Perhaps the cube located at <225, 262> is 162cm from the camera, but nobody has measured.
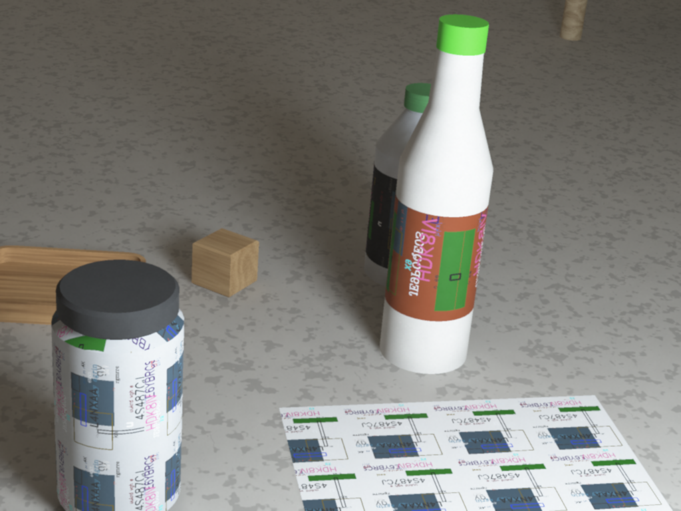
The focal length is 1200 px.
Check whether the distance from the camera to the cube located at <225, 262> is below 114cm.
yes

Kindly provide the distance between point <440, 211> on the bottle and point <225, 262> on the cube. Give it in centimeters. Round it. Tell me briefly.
Approximately 19cm.

